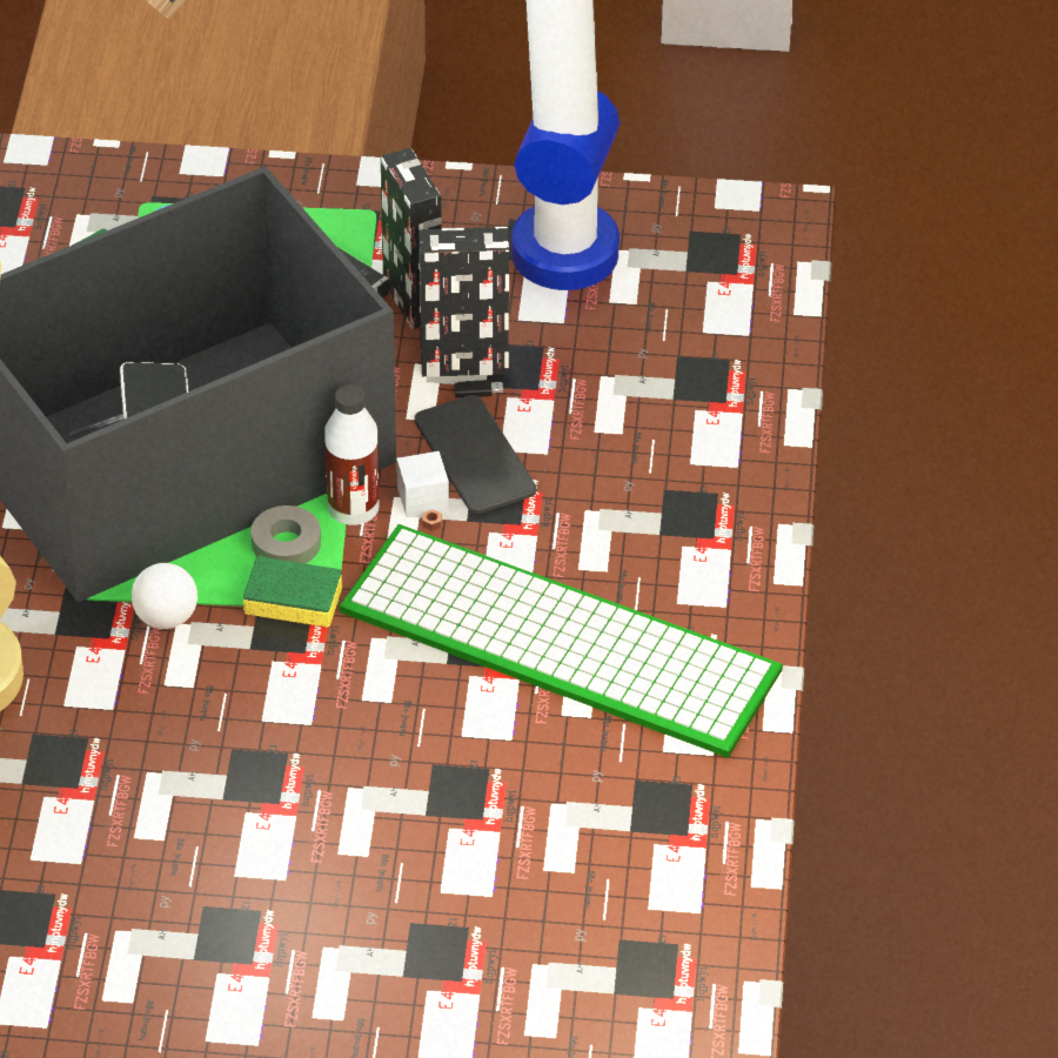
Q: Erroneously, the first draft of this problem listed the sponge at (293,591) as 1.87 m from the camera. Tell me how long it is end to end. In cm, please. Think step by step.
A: Distance ≈ 458.0 cm
Edges: (247, 584), (338, 598)
Size in the image = √((338 − 247)² + (598 − 584)²) = 92 px
Focal length ≈ 4510 px
Actual size = distance × size in the image / focal length = 458.0 × 92 / 4510 = 9.3 cm
